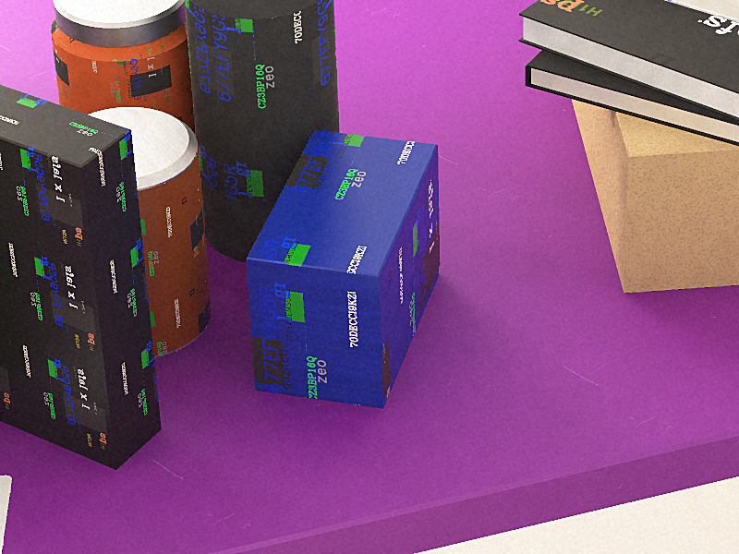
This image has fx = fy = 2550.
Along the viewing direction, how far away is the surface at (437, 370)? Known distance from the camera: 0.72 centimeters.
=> Roughly 127.7 centimeters. The 0.72 centimeters figure must have the wrong number or unit.
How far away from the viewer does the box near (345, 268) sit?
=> 121.1 centimeters
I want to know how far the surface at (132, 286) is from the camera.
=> 118.4 centimeters
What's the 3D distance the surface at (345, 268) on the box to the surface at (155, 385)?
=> 10.8 centimeters
